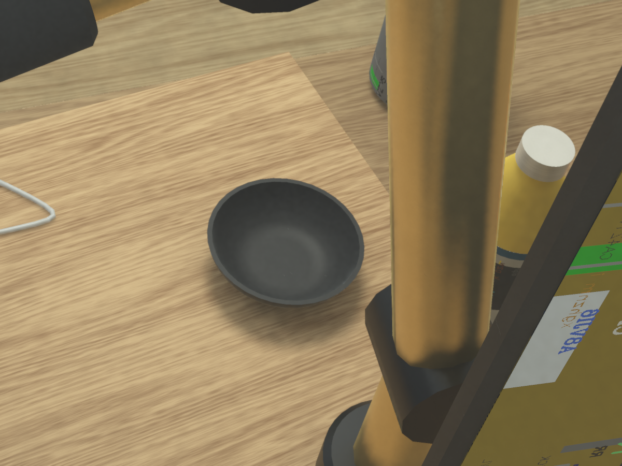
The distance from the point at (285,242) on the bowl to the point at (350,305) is 6 cm.
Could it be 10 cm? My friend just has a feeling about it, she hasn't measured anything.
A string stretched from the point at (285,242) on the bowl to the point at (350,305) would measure 6 cm.
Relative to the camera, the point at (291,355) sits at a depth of 80 cm.
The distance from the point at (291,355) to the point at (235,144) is 17 cm.
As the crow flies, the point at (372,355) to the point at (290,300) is 6 cm.
